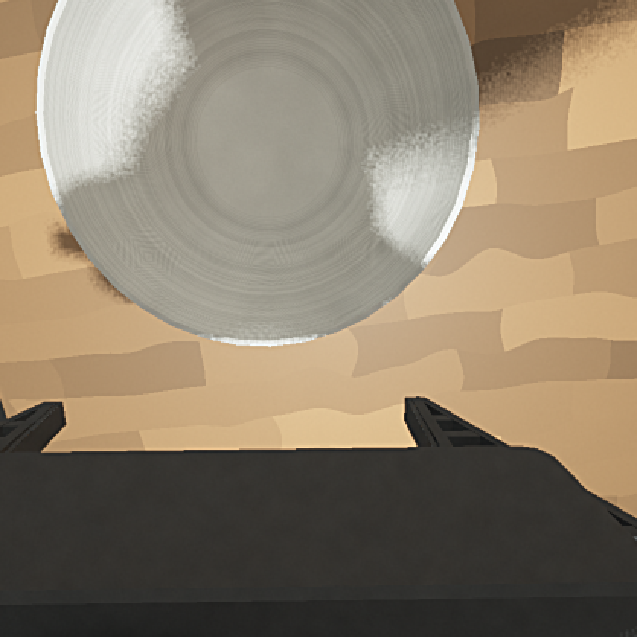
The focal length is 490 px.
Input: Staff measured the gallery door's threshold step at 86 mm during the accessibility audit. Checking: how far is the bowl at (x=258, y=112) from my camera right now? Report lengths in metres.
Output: 0.268 m
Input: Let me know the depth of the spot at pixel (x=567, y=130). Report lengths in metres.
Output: 0.278 m
